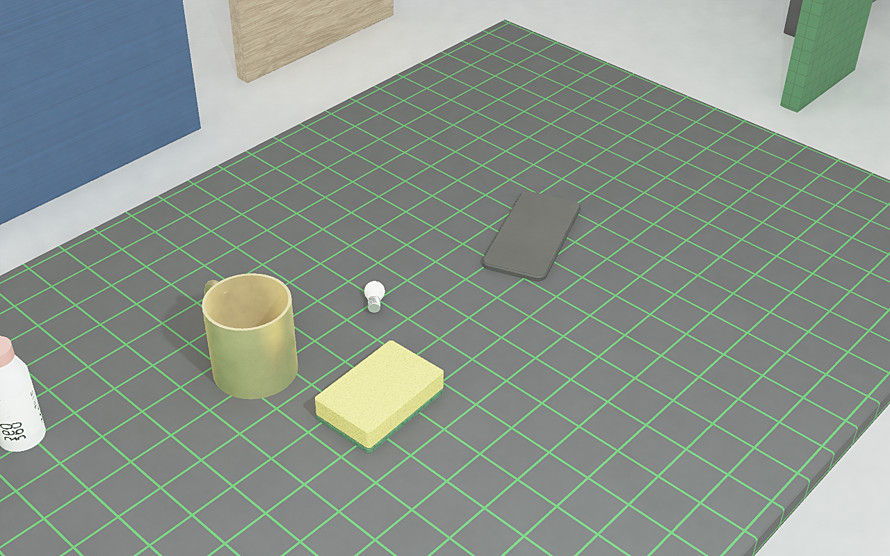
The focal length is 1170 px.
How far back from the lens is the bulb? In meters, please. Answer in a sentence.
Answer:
The distance from the camera to the bulb is 1.278 metres.
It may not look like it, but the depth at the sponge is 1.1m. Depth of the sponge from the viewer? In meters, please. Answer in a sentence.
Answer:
The sponge is at a depth of 1.1 metres.
